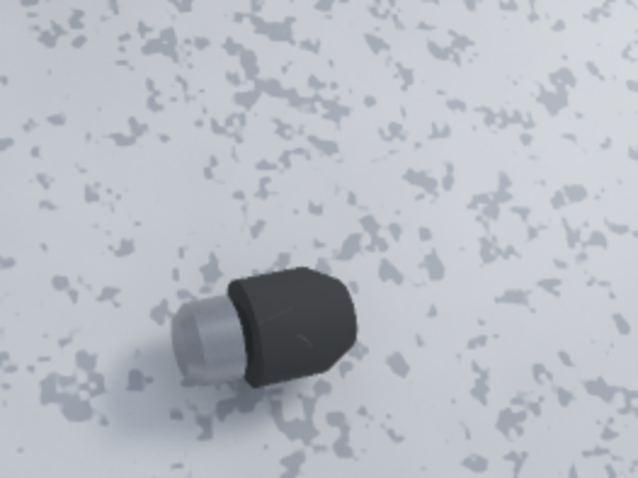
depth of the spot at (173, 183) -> 0.255 meters from the camera.
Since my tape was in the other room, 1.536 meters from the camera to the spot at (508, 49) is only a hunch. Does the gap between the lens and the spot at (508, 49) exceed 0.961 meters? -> No.
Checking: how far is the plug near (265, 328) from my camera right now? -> Maybe 0.225 meters.
